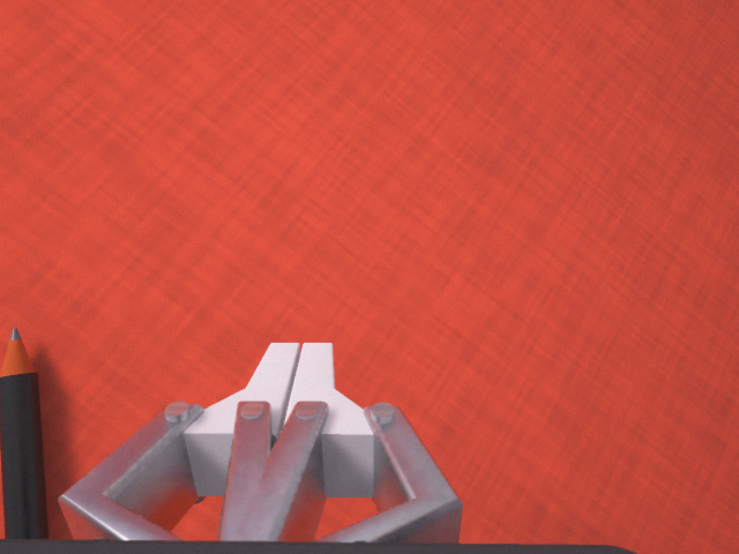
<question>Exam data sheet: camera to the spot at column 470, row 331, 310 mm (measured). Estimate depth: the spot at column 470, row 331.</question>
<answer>It's 310 mm.</answer>
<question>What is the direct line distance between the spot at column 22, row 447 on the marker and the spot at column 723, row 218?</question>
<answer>I get 495 mm.</answer>
